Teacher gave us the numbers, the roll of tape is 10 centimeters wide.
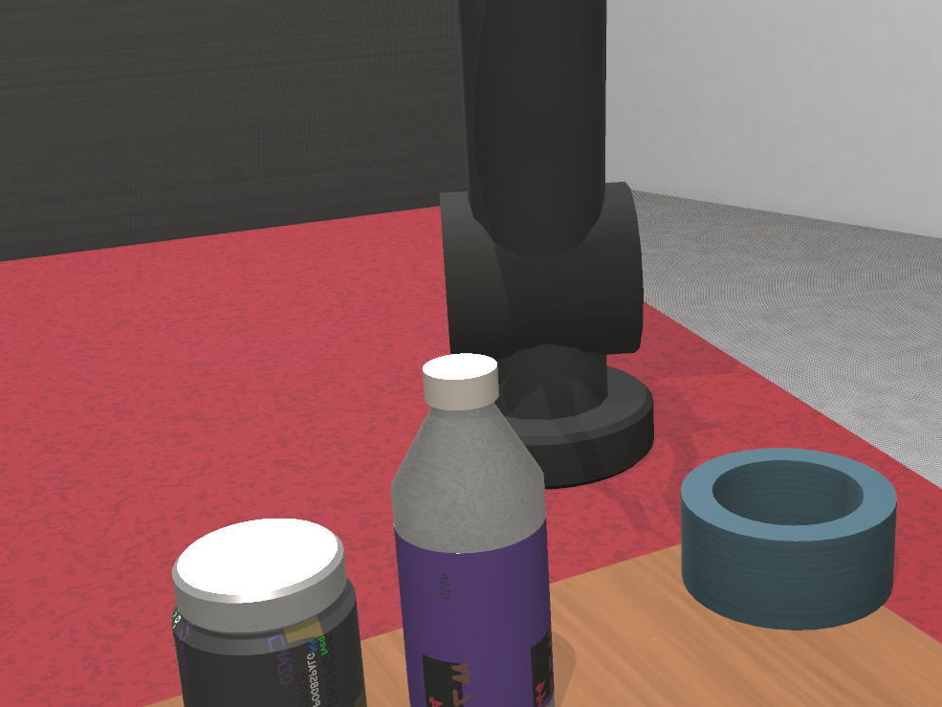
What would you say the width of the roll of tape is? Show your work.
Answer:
True size ≈ 10.0 cm (as stated)
Answer: 10.0 cm
